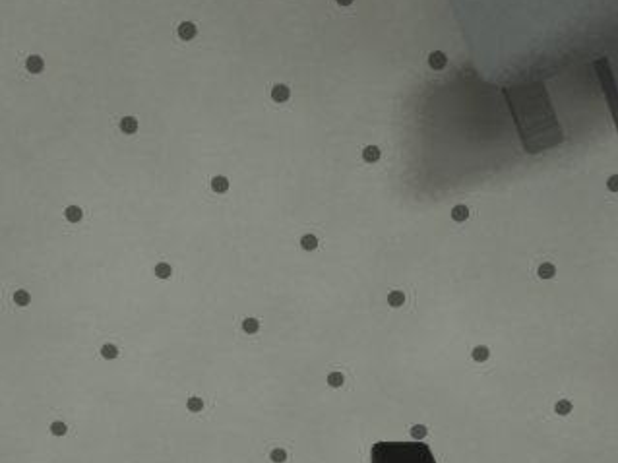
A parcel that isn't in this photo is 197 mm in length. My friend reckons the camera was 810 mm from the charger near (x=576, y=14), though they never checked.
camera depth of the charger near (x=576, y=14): 147 mm
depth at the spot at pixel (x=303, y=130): 185 mm
